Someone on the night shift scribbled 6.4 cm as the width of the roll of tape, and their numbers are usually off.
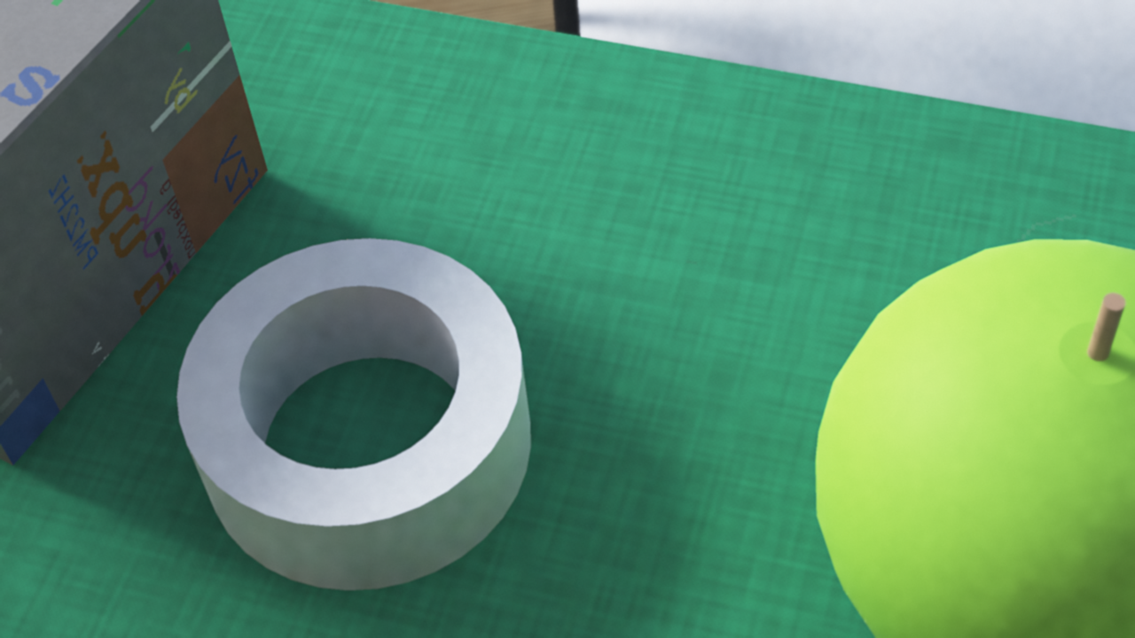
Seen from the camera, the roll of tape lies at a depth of 27.9 cm.
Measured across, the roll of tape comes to 4.8 cm.
